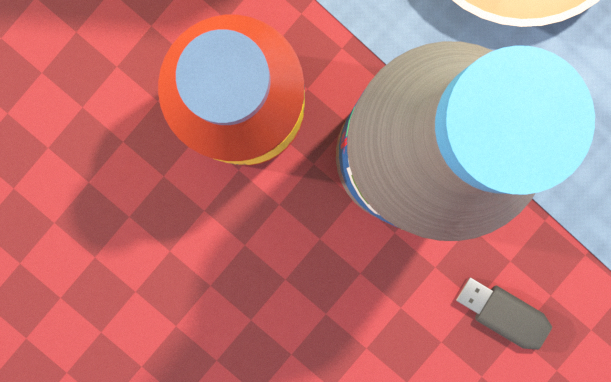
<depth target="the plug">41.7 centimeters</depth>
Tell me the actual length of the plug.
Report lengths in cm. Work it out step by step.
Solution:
Distance = 41.7 cm (given)
Opposite edges: (461, 288), (545, 338)
Span in the image = sqrt((545 - 461)^2 + (338 - 288)^2) = 98 px
Focal length: about 950 px
Physical span = distance * span in the image / focal length = 41.7 * 98 / 950 = 4.3 cm
